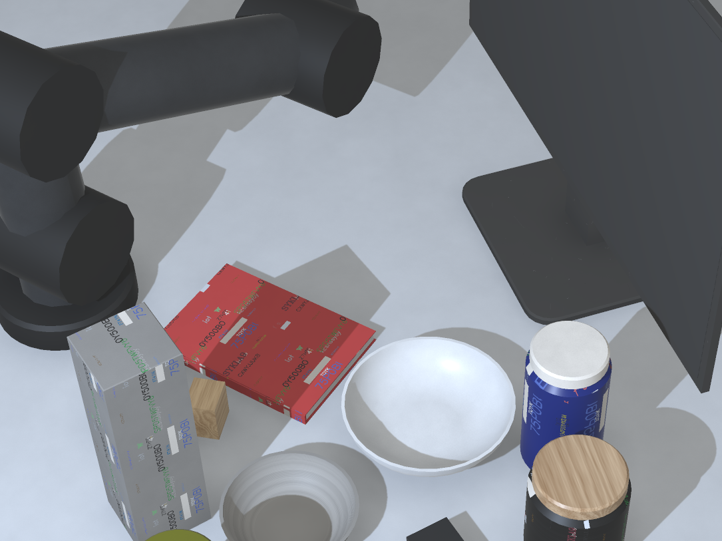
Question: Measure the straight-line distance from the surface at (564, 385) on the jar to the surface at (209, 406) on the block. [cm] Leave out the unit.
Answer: 33

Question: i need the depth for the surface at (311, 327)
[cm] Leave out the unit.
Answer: 150

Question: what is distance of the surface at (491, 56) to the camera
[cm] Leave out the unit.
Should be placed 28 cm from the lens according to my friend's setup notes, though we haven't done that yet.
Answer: 169

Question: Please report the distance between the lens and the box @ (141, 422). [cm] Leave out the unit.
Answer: 123

